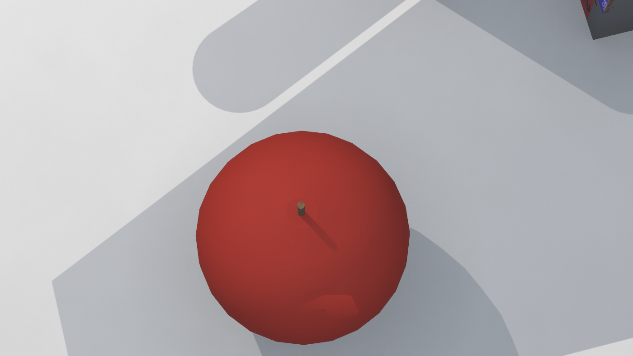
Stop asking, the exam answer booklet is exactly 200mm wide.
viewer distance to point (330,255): 606mm.
